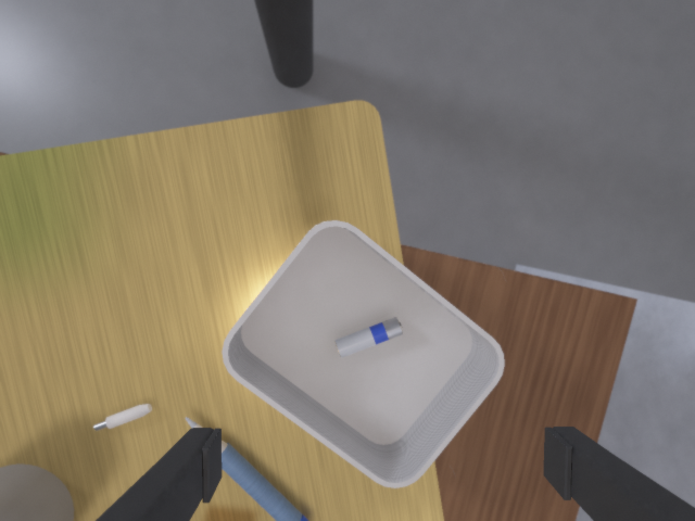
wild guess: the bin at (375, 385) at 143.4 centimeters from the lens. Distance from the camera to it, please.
approx. 35.2 centimeters
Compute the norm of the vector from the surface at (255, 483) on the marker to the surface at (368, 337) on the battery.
approx. 14.1 centimeters
